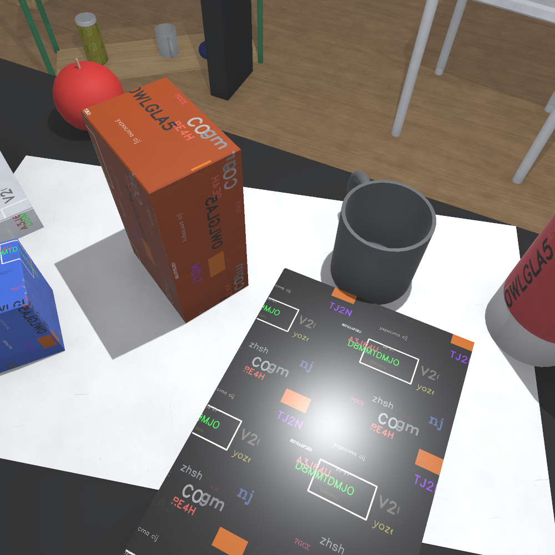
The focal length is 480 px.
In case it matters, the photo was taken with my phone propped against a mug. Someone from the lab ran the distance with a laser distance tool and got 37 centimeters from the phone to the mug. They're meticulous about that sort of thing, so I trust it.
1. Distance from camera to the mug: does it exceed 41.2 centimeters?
No.
